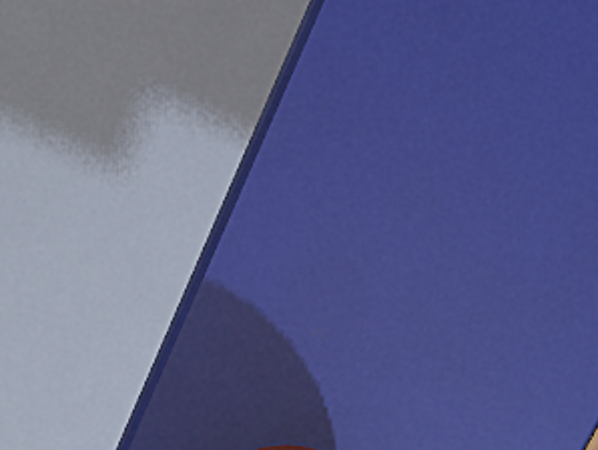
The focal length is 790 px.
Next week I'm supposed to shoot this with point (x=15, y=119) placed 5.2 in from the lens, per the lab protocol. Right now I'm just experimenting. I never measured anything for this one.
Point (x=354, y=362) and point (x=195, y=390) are 1.8 in apart.
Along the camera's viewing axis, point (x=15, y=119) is 38.2 in out.
